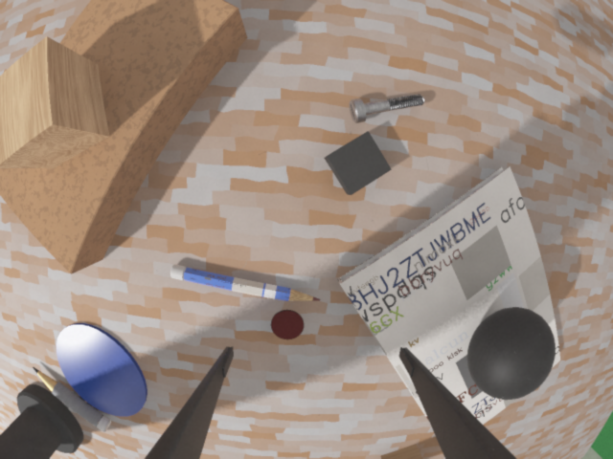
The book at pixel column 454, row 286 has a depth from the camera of 7.5 in.
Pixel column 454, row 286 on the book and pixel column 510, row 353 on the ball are 2.5 in apart.
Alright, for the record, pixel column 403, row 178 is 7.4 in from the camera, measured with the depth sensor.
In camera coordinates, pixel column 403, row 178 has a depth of 7.4 in.
